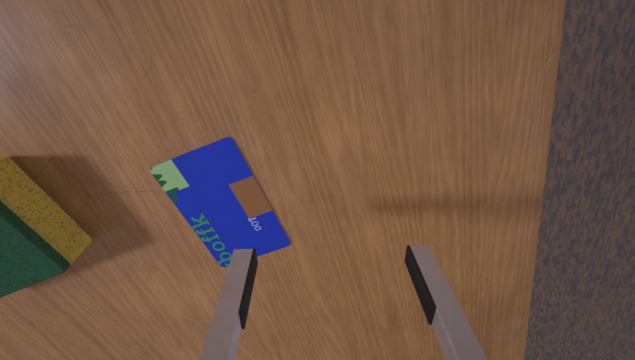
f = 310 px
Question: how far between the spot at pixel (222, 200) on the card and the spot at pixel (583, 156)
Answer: The distance is about 136 cm.

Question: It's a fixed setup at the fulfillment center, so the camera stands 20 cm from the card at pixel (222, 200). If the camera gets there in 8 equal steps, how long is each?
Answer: It works out to 2.5 cm.

